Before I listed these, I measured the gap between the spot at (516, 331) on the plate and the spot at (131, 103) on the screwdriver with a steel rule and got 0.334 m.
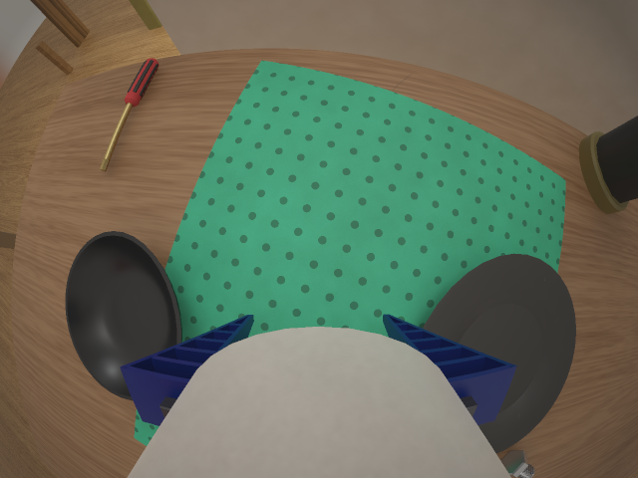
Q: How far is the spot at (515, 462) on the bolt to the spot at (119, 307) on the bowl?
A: 0.318 m
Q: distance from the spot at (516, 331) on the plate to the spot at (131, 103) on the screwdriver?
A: 0.334 m
